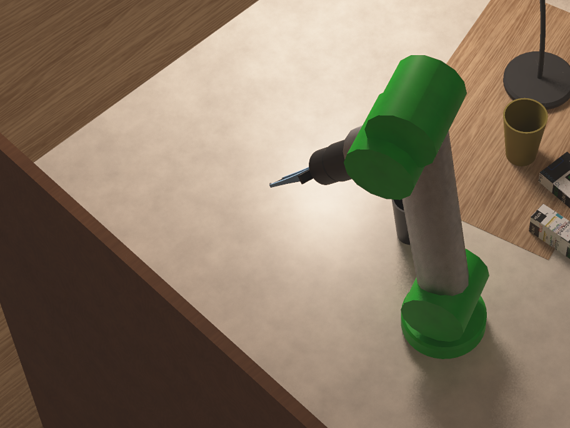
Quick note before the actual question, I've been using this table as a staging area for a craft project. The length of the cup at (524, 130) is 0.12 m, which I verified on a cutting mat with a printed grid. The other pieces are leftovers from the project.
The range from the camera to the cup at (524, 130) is 2.97 m.
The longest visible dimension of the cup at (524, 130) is 0.12 m.
